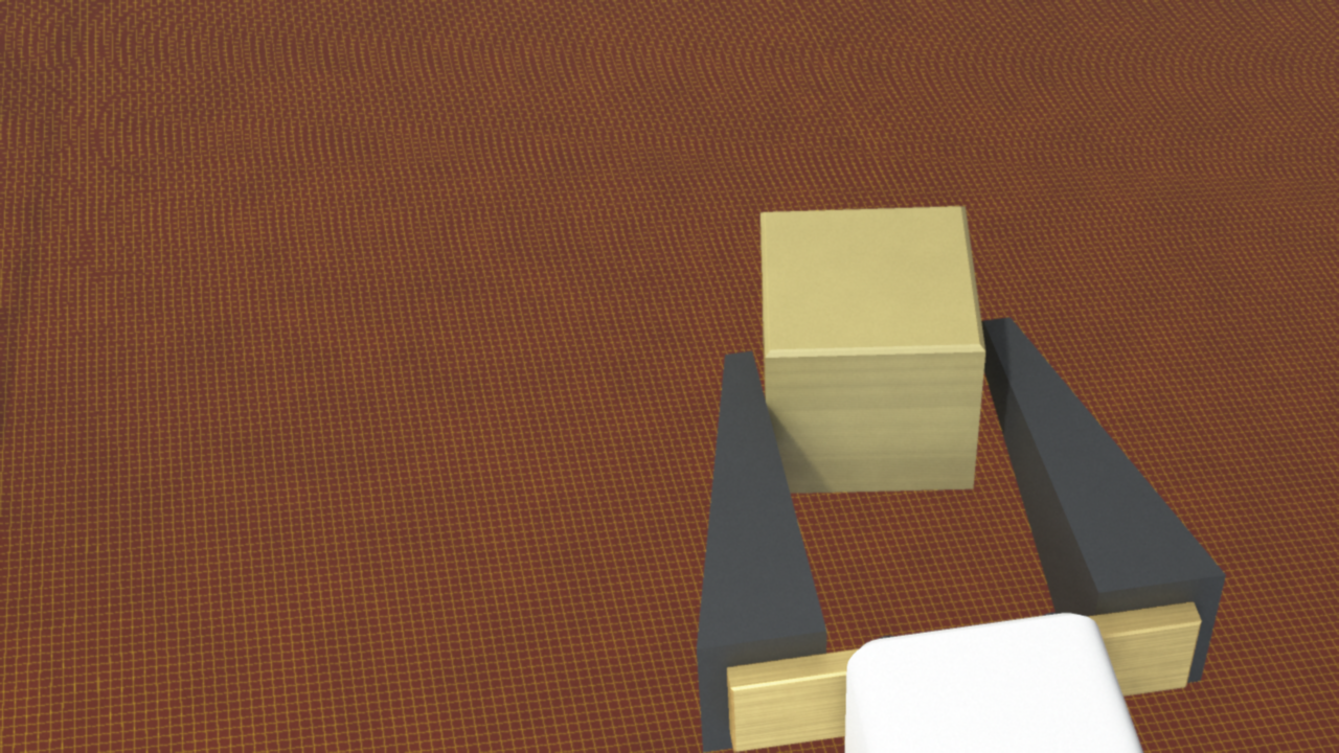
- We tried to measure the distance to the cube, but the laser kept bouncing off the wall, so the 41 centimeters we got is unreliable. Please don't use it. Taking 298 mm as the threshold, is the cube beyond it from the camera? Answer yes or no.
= yes
